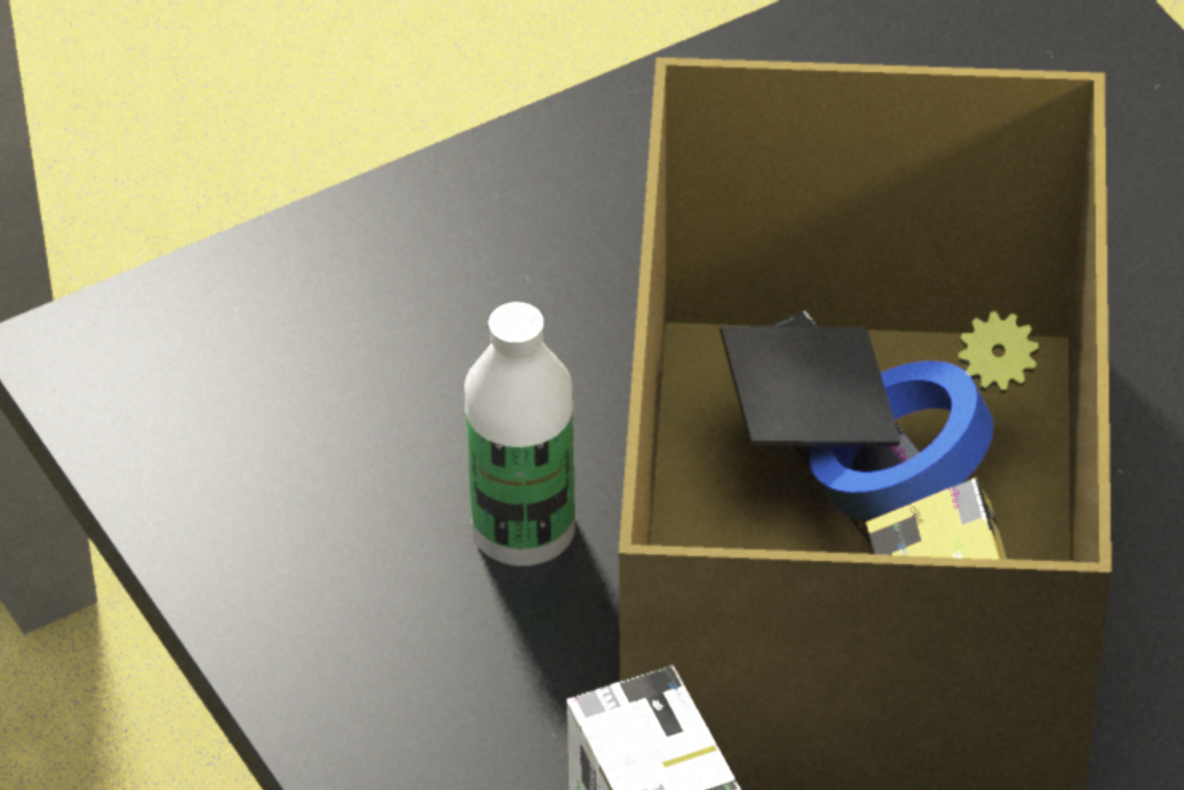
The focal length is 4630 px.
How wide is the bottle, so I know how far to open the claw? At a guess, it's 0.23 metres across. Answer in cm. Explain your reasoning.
Depth ≈ 266.0 cm
Endpoints: (467, 436), (572, 432)
Size in the image = √((572 - 467)² + (436 - 432)²) = 105 px
True size = depth · size in the image / focal length = 266.0 · 105 / 4630 = 6.0 cm
